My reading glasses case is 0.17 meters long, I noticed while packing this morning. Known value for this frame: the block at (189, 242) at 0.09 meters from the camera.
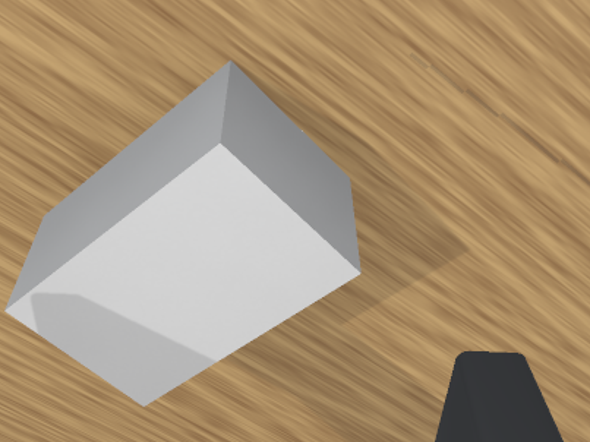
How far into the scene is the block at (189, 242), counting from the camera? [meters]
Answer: 0.09
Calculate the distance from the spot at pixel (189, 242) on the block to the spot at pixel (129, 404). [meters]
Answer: 0.06
